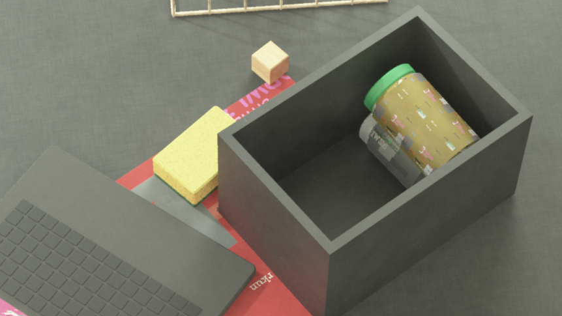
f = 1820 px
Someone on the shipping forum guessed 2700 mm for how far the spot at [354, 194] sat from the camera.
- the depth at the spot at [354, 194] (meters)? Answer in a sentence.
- Along the camera's viewing axis, the spot at [354, 194] is 2.2 m out.
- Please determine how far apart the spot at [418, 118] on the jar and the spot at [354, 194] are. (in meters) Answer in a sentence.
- The vector from the spot at [418, 118] on the jar to the spot at [354, 194] has a length of 0.16 m.
